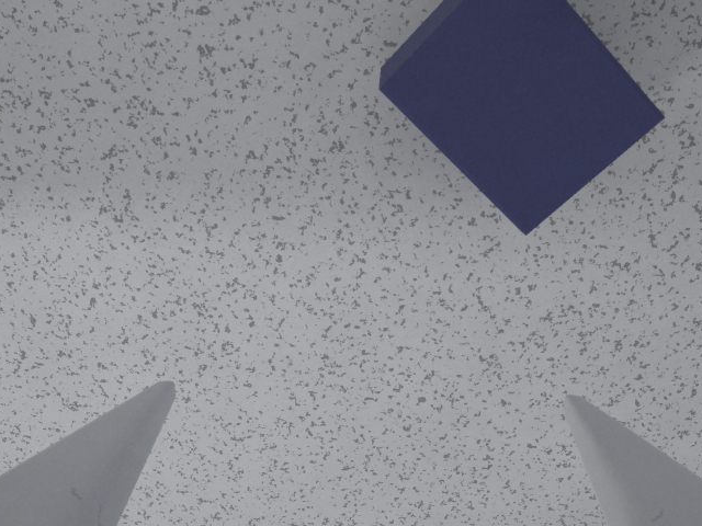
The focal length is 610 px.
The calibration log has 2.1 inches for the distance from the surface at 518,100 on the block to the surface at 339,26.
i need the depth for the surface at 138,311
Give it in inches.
about 7.4 inches
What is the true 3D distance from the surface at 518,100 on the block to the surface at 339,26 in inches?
2.1 inches
